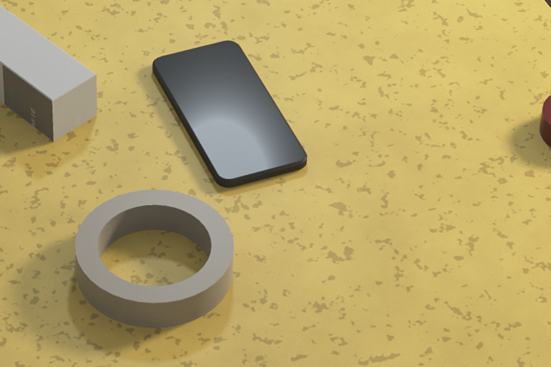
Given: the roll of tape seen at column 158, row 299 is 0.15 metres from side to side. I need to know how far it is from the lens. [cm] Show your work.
True span ≈ 15.0 cm, as given
Endpoints: (75, 258), (233, 258)
Apparent span = 233 - 75 = 158 px
Focal length ≈ 2410 px
Distance = focal length × true span / apparent span = 2410 × 15.0 / 158 = 228.8 cm
